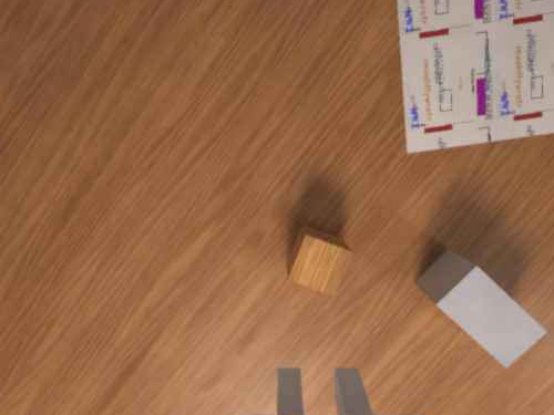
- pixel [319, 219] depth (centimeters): 25.7
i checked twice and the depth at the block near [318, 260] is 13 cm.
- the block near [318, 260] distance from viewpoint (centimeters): 13
